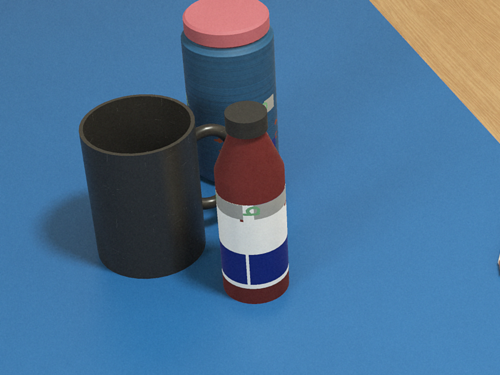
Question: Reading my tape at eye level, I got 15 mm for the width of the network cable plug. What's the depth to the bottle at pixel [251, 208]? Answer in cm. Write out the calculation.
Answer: True size: about 5.0 cm
Opposite edges: (217, 204), (285, 200)
Apparent size = sqrt((285 - 217)^2 + (204 - 200)^2) = 68 px
Focal length: about 1180 px
Distance = focal length * true size / apparent size = 1180 * 5.0 / 68 = 86.8 cm
